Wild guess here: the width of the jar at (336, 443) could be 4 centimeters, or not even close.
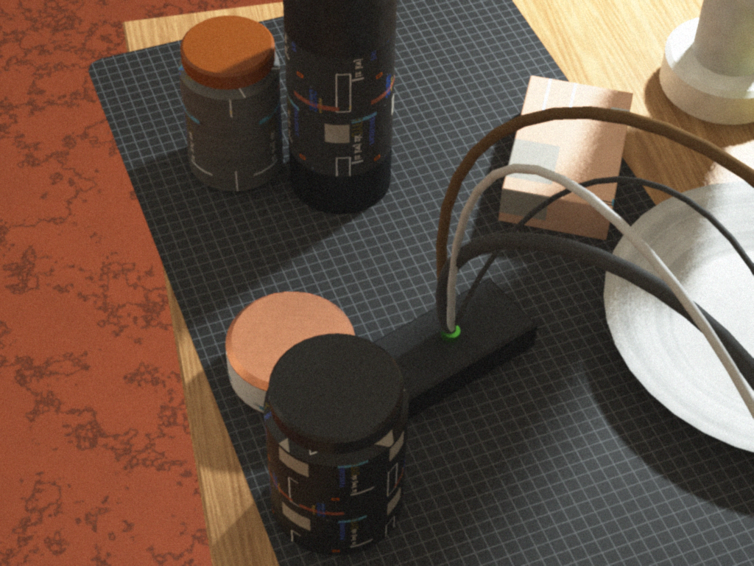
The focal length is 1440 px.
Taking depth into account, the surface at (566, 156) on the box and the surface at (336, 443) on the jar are 36.3 centimeters apart.
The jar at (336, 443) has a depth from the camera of 78.4 centimeters.
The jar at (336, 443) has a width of 7.9 centimeters.
